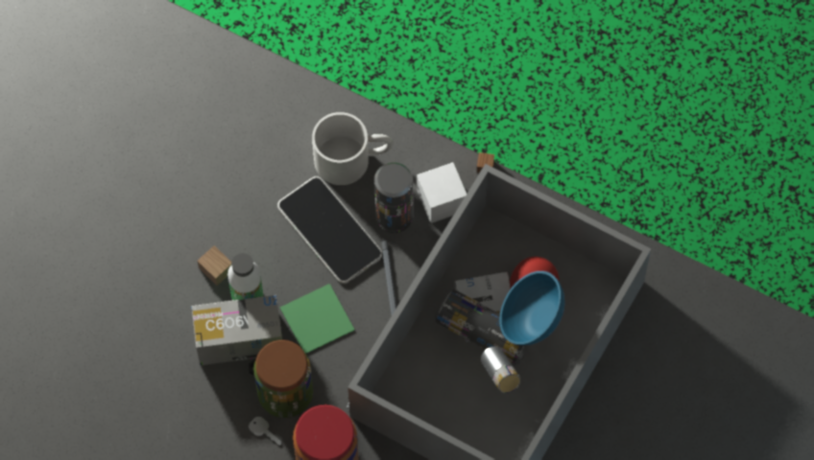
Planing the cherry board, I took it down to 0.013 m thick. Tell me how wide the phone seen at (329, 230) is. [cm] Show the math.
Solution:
Distance: about 381.8 cm
Opposite edges: (309, 247), (349, 213)
Span in pixels = sqrt((349 - 309)^2 + (247 - 213)^2) = 52 px
Focal length: about 2690 px
Physical span = distance * span in pixels / focal length = 381.8 * 52 / 2690 = 7.4 cm
